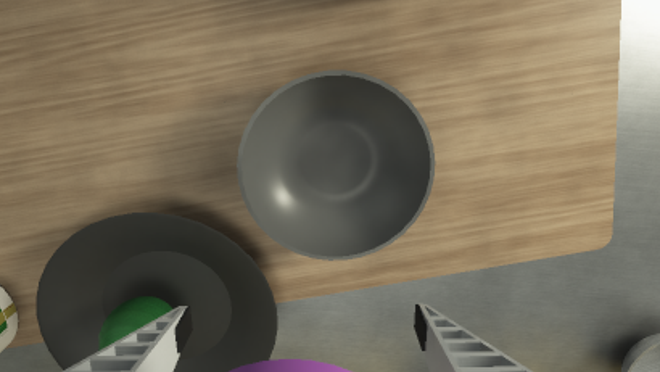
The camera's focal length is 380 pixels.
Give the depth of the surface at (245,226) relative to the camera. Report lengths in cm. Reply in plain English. The range from the camera to the surface at (245,226) is 30 cm.
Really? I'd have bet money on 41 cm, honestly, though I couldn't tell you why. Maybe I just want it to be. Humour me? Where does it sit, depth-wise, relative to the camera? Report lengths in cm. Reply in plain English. The distance between the lens and the surface at (245,226) is 30 cm.
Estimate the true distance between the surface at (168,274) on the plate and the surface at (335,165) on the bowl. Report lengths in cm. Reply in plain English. The surface at (168,274) on the plate and the surface at (335,165) on the bowl are 16.1 cm apart.
